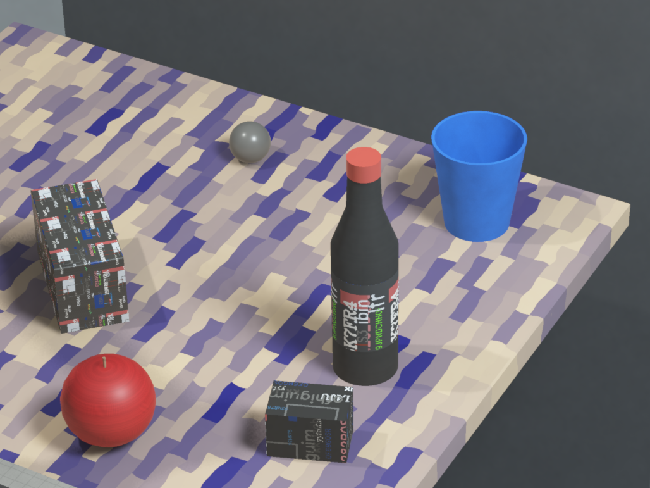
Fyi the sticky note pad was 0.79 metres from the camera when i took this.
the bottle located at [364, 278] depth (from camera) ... 2.02 metres
